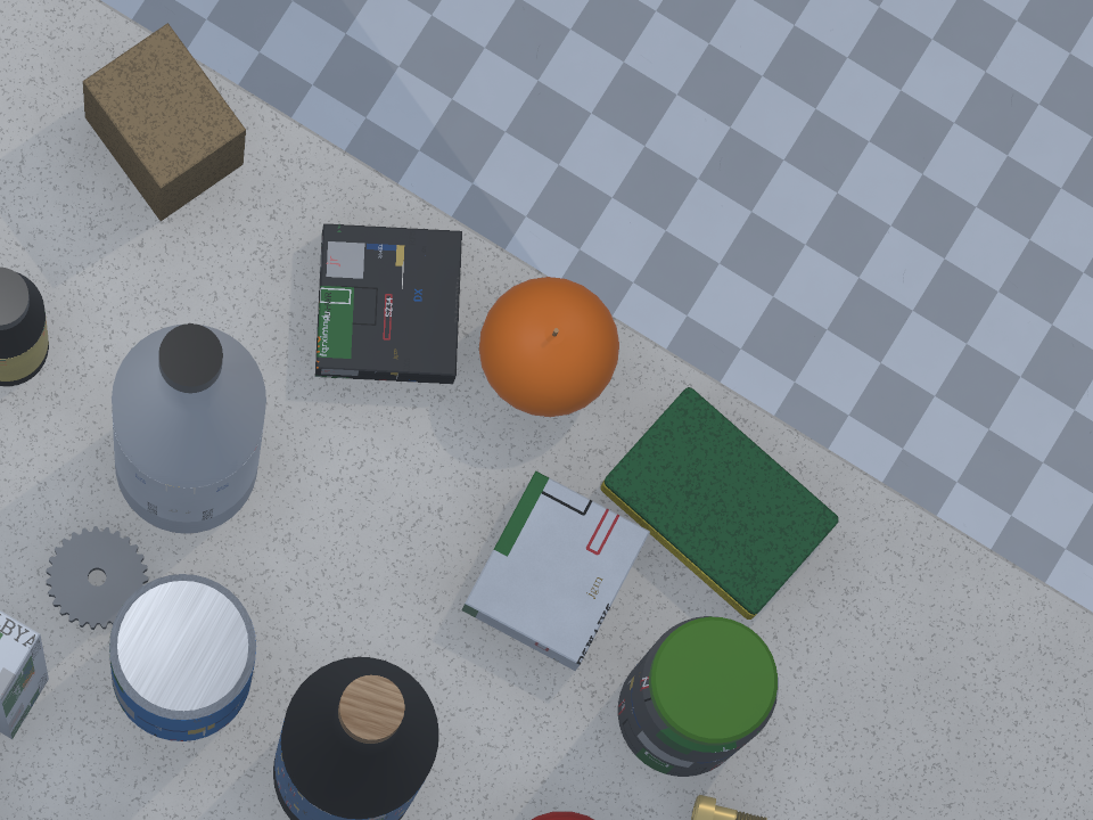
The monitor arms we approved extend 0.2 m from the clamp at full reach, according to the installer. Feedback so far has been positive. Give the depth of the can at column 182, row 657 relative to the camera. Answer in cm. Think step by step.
Physical size ≈ 7.3 cm
Edges: (111, 657), (255, 657)
Apparent size = 255 - 111 = 144 px
Focal length ≈ 4540 px
Depth = focal length * physical size / apparent size = 4540 * 7.3 / 144 = 230.2 cm
